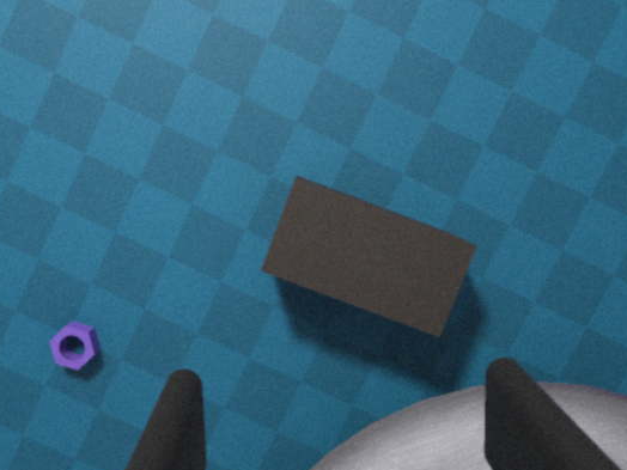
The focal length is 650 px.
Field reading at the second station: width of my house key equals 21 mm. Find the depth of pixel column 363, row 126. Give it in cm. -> 20.7
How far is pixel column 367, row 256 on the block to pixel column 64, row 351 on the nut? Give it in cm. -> 10.5
